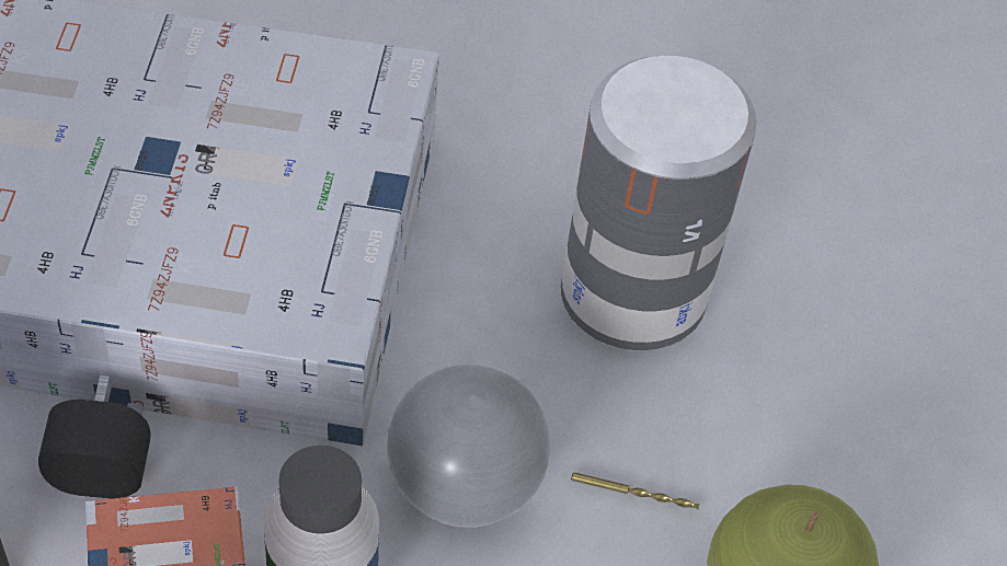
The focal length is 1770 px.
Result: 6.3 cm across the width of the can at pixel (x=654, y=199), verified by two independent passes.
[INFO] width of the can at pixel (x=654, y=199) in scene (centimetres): 6.3
